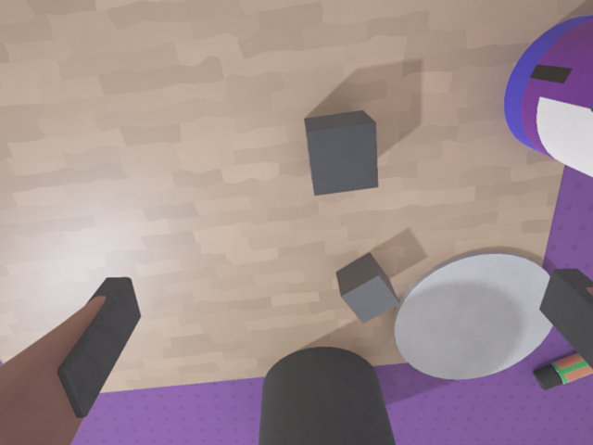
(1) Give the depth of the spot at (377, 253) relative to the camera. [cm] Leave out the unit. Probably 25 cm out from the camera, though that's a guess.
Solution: 21.4
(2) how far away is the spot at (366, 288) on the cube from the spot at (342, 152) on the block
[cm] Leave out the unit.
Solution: 7.7
